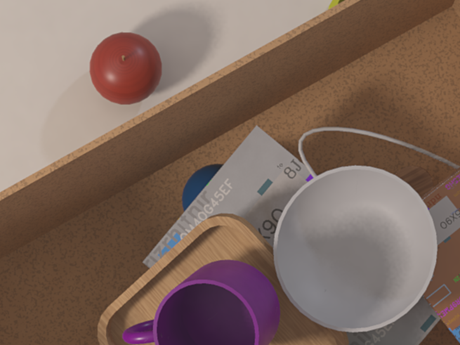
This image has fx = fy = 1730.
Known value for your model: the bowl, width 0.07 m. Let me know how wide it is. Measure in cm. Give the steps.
True size = 7.0 cm (from the question)
So the width is 7.0 cm.
